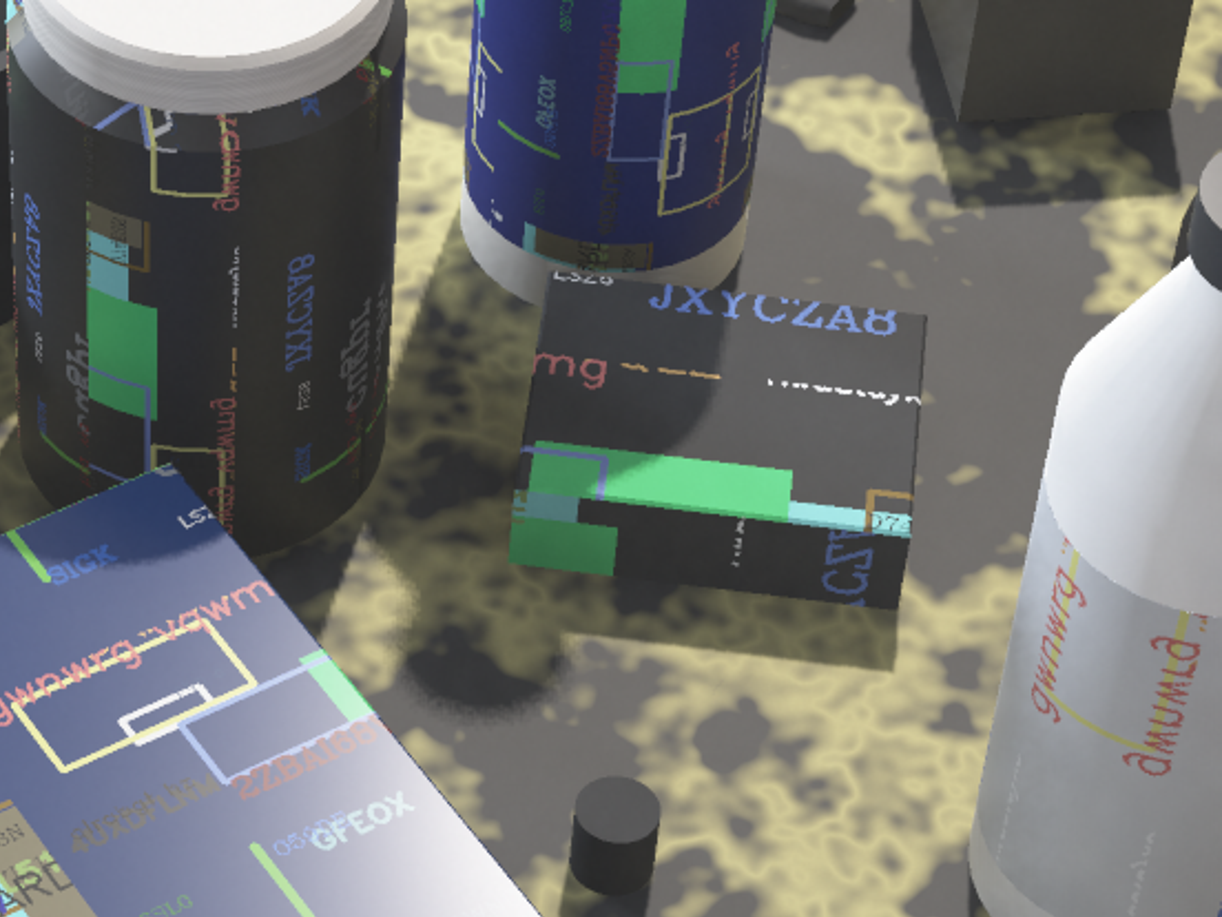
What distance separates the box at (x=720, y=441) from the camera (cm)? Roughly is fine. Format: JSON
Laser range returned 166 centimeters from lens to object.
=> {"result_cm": 166}
